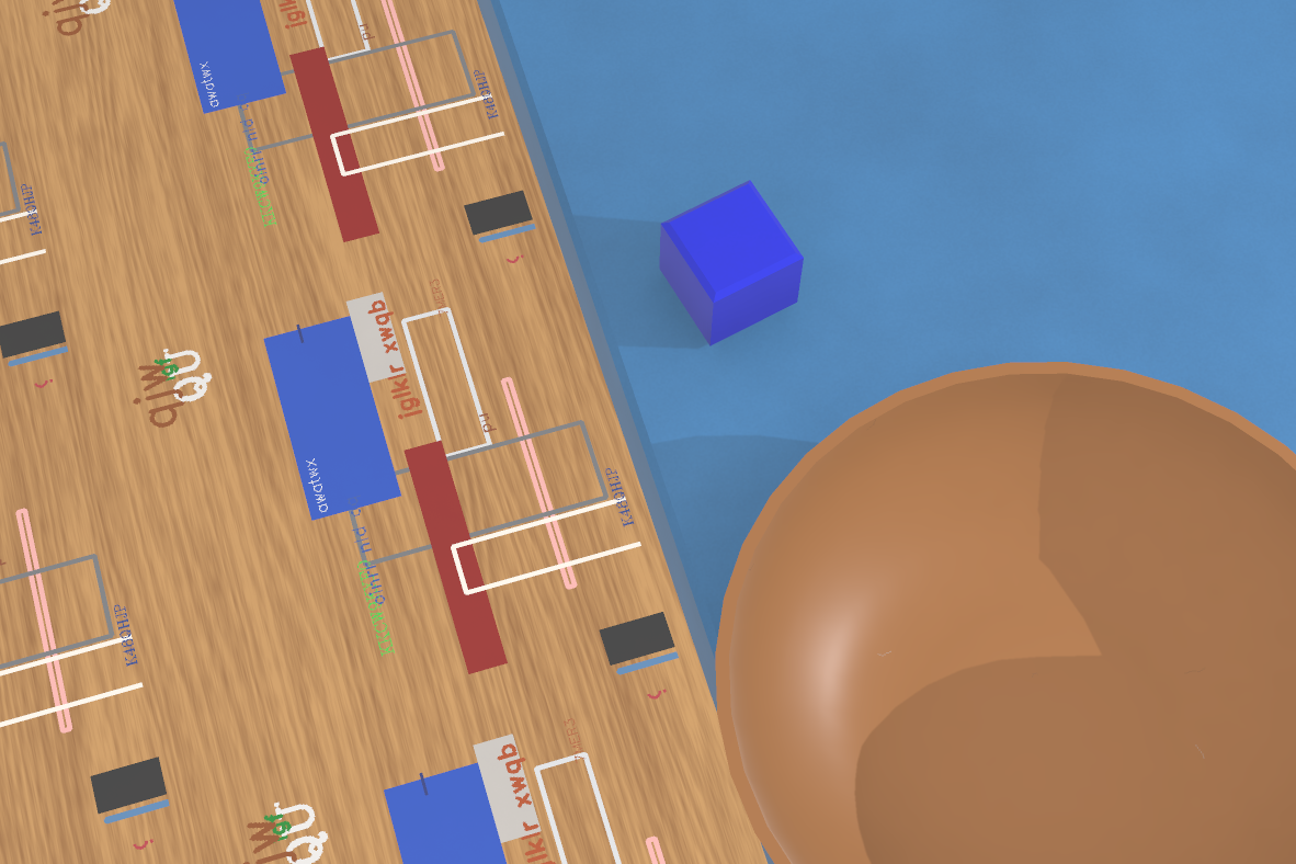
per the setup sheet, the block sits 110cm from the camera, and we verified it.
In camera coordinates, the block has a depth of 110cm.
